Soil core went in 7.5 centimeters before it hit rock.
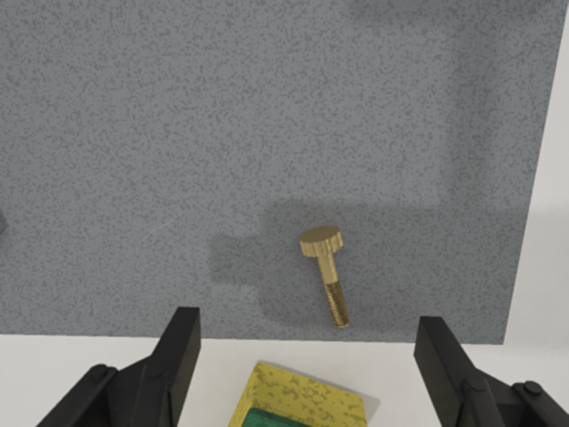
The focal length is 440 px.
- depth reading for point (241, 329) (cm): 22.3
